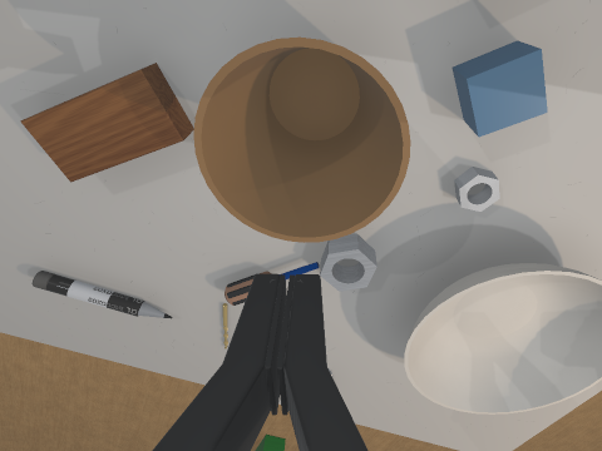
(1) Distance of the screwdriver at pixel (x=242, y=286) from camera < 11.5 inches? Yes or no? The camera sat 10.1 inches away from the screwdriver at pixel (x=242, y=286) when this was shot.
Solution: Yes
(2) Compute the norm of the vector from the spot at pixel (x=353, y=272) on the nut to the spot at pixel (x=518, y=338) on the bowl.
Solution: 5.8 inches
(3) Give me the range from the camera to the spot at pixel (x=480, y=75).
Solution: 6.1 inches
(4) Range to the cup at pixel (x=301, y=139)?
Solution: 7.9 inches
